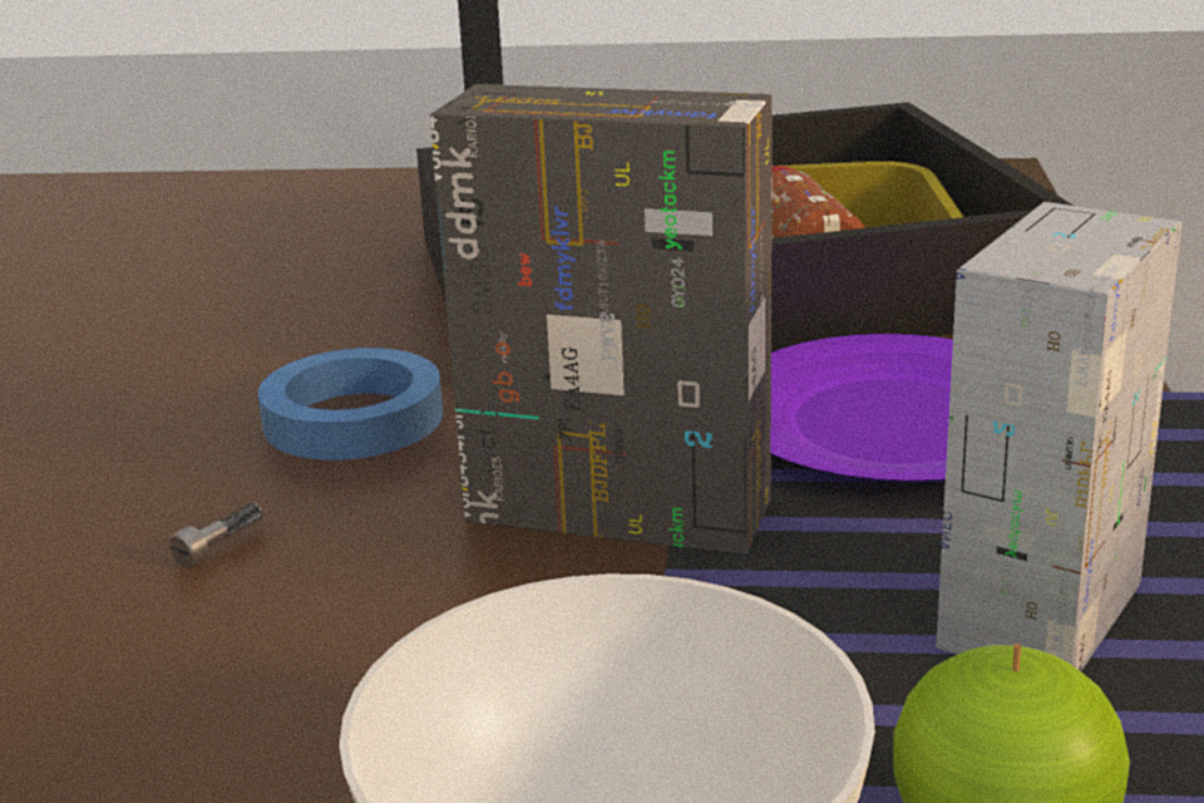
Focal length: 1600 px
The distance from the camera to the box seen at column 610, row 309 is 30 inches.
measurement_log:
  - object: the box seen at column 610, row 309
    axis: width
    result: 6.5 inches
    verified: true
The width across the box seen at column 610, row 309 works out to 6.5 inches.
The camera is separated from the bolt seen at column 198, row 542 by 32.8 inches.
